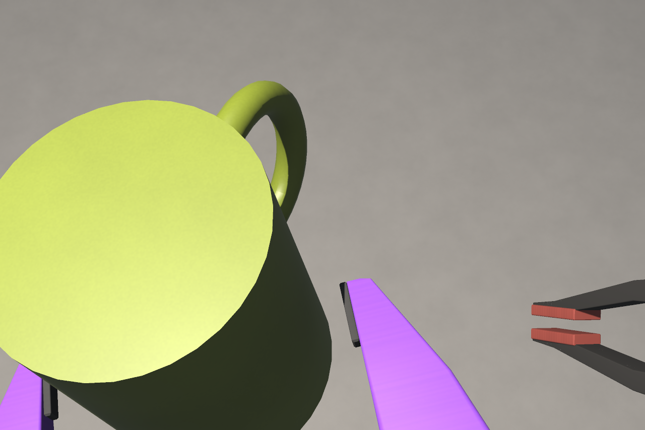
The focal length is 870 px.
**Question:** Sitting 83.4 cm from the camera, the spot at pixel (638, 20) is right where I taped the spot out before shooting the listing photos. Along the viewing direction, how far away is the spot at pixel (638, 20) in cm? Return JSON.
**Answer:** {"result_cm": 83.4}

